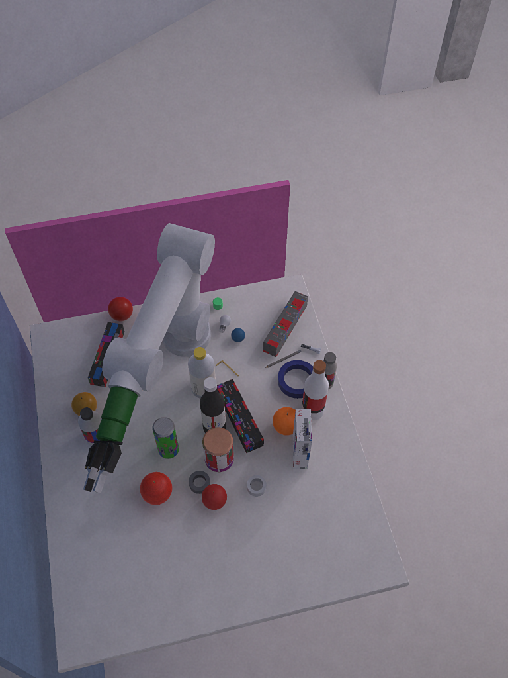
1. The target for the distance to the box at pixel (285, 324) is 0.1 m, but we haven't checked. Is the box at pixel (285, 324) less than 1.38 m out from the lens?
no
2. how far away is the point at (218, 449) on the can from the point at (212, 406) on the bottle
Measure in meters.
0.1 m
